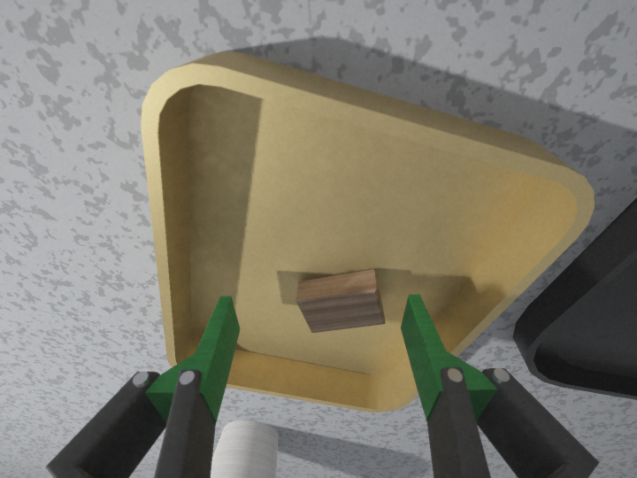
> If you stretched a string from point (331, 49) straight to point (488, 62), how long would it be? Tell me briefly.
They're about 1.9 inches apart.
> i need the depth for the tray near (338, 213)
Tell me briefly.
The camera is 4.8 inches from the tray near (338, 213).
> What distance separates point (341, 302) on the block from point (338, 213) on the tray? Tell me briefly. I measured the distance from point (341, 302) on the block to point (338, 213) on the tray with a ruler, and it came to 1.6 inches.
Based on your figure, 1.6 inches.
